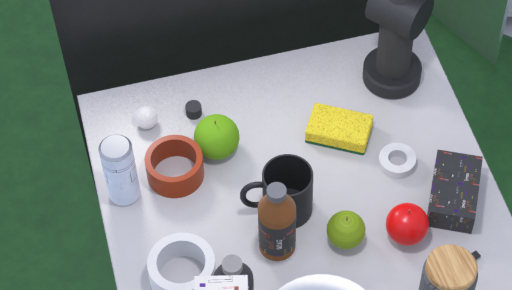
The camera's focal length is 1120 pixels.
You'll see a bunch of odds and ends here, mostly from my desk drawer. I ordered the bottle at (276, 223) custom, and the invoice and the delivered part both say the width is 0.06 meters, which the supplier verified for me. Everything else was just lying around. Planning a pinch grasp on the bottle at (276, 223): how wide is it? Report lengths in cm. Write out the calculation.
Real span = 6.0 cm (as stated)
No estimate is needed, so the answer is 6.0 cm.
